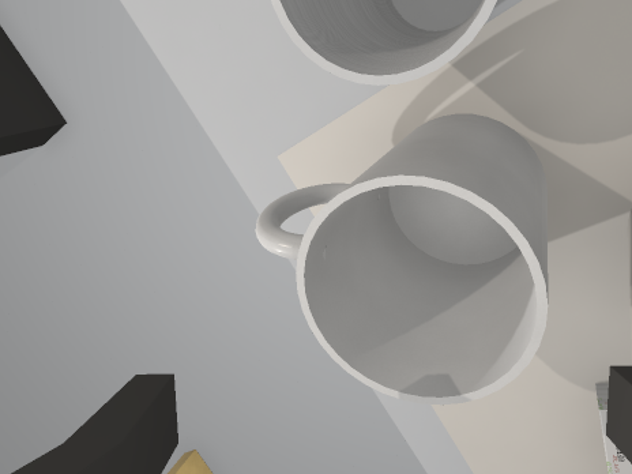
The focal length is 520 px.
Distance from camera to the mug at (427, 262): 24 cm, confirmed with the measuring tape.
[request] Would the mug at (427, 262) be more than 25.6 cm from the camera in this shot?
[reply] No
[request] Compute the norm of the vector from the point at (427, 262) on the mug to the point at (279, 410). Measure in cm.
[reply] It comes to 131.1 cm.
